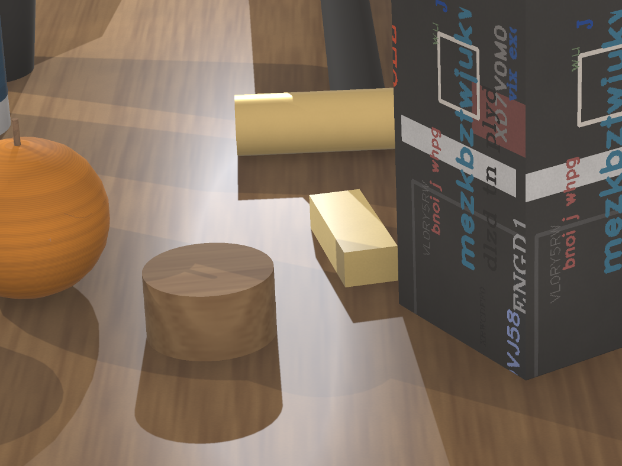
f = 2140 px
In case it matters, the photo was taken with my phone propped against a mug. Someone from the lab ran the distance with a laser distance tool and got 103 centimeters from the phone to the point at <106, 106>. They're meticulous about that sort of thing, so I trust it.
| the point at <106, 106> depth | 103 centimeters |
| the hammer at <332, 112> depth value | 95 centimeters |
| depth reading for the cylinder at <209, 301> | 76 centimeters |
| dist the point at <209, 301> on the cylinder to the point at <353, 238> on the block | 9 centimeters |
